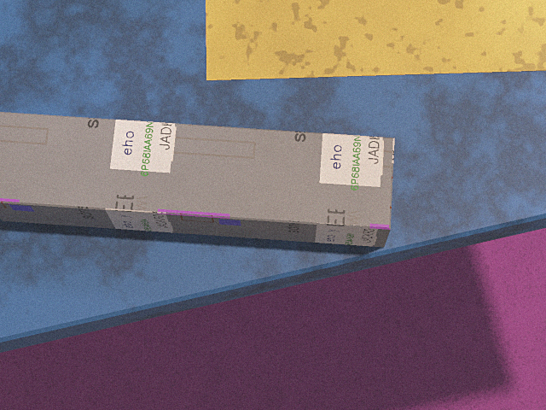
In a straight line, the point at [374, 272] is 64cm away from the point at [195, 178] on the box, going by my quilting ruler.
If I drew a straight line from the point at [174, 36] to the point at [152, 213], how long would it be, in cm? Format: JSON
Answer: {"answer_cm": 9.7}
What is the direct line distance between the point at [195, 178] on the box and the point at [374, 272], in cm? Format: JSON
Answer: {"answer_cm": 64}
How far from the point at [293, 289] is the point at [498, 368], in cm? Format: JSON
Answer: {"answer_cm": 20.6}
